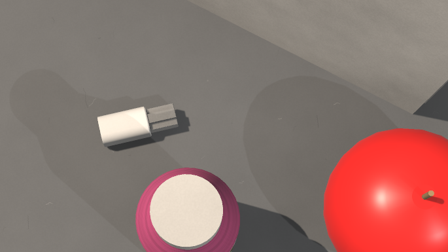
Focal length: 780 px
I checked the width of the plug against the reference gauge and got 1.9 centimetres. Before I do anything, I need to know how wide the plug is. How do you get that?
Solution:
Real size = 1.9 cm (from the question)
So the width is 1.9 cm.
